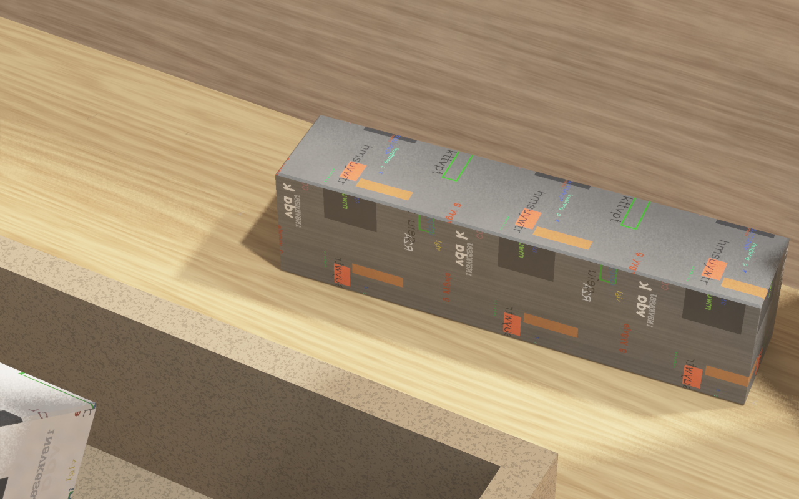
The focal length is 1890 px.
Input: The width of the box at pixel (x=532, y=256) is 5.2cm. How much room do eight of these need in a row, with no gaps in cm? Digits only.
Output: 41.6
